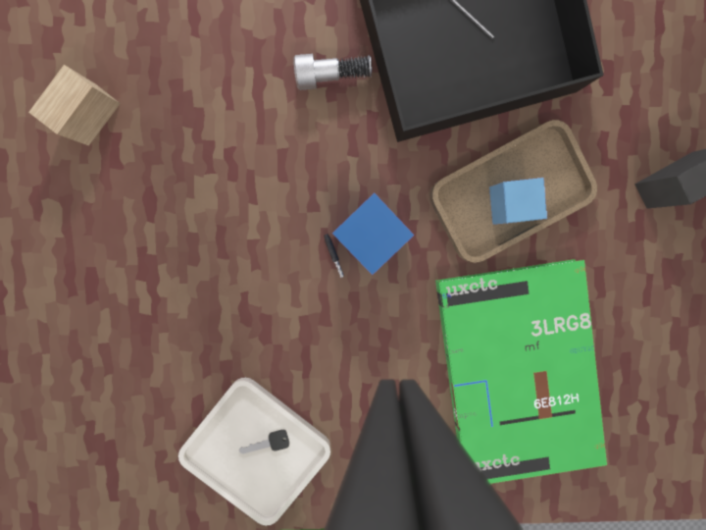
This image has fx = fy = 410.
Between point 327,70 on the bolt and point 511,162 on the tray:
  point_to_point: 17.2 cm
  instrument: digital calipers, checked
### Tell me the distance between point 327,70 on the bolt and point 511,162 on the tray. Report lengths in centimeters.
17.2 cm.

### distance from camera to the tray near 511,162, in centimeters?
~35.1 cm.

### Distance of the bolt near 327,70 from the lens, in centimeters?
~32.5 cm.

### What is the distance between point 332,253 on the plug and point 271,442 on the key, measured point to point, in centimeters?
~17.5 cm.

